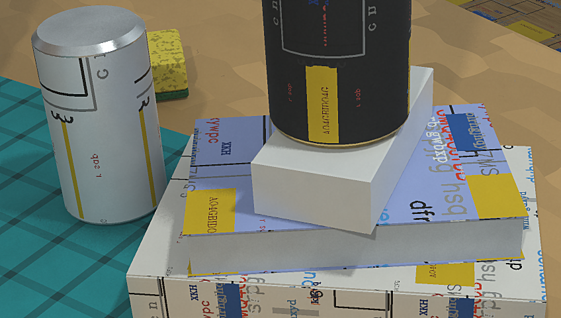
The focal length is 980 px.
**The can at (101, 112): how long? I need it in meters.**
0.133

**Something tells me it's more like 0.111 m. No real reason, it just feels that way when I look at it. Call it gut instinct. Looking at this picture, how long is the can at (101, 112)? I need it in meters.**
0.133

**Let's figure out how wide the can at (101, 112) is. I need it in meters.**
0.064

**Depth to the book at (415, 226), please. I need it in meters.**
0.496

